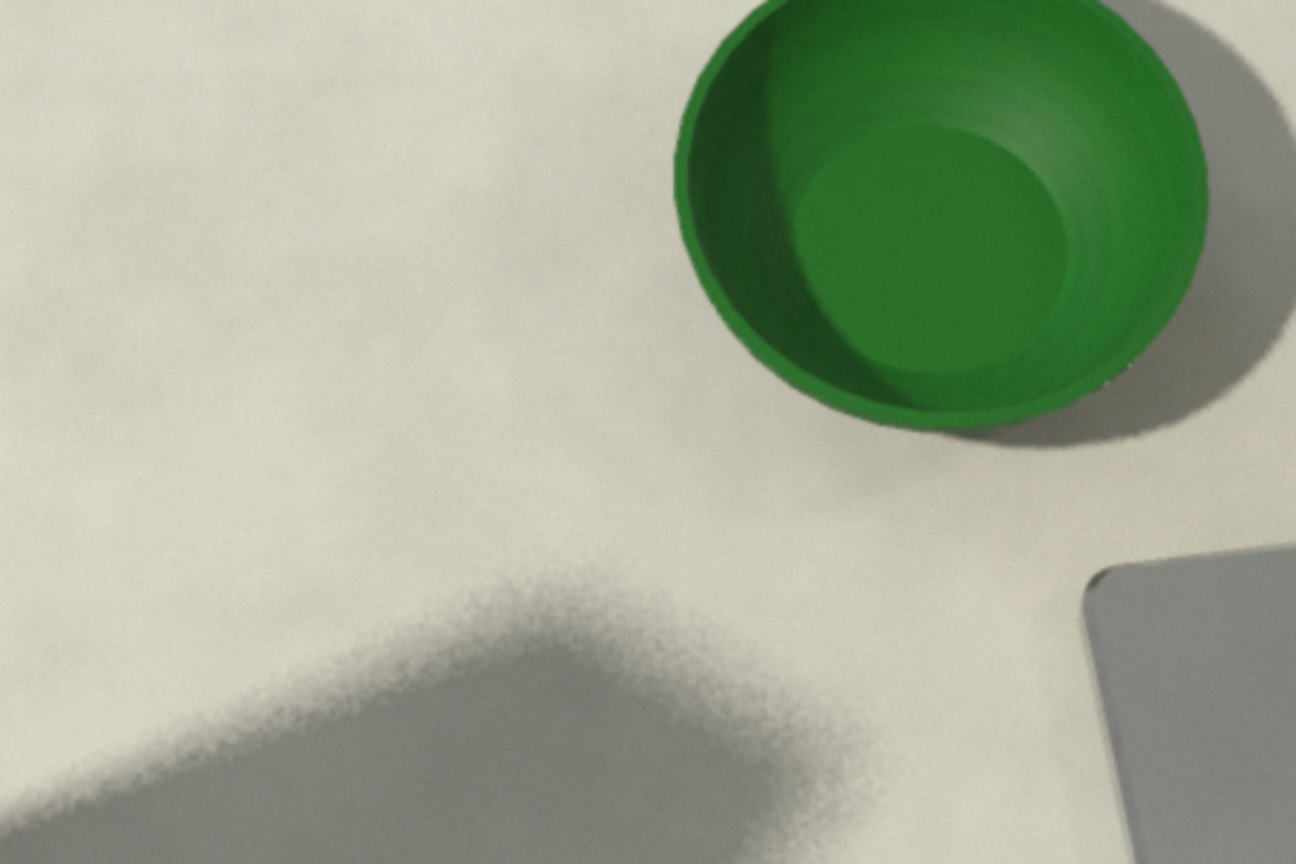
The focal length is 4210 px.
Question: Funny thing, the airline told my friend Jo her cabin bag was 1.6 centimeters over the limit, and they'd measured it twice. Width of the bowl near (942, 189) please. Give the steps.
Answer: Depth ≈ 86.9 cm
Edges: (757, 7), (1121, 370)
Apparent size = √((1121 − 757)² + (370 − 7)²) = 514 px
Real size = depth × apparent size ÷ focal length = 86.9 × 514 ÷ 4210 = 10.6 cm
